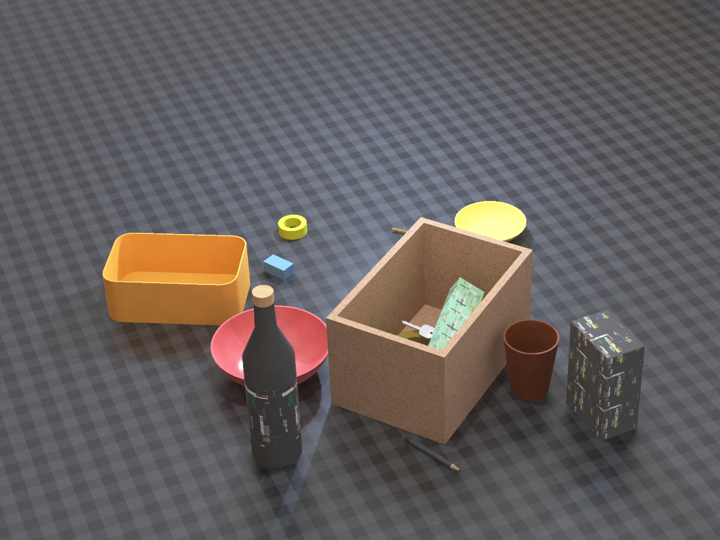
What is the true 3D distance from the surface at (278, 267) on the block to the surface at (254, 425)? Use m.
0.47 meters
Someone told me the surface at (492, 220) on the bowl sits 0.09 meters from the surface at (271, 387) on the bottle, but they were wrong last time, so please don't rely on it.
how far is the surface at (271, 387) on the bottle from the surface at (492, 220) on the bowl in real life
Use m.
0.74 meters
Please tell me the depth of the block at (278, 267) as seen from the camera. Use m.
2.66 meters
